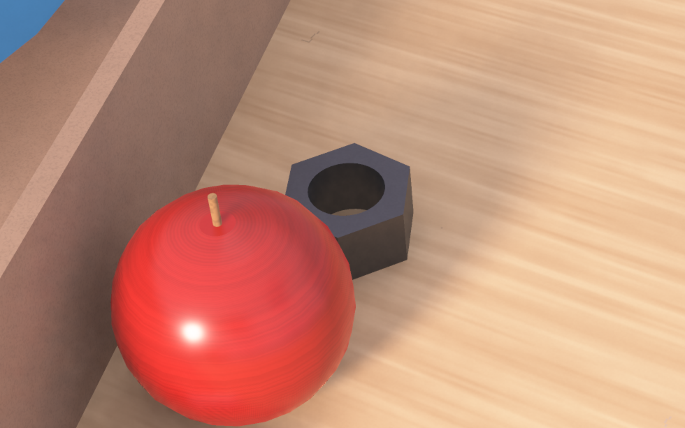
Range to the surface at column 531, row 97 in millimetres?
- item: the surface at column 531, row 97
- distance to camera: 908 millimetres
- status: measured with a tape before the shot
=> It's 908 millimetres away.
